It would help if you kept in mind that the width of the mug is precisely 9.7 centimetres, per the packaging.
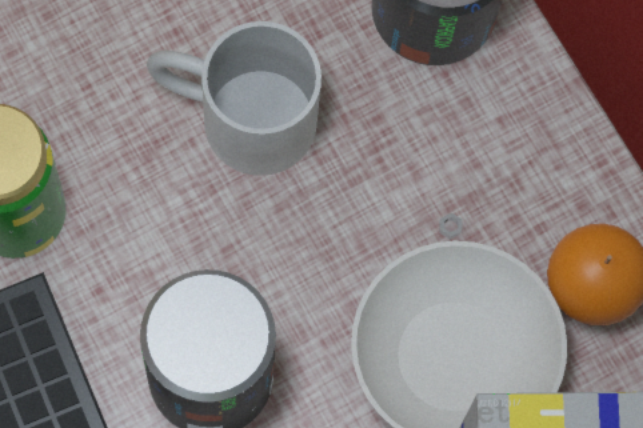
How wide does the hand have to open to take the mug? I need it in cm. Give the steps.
Real size ~ 9.7 cm (as stated)
No estimate is needed, so the answer is 9.7 cm.
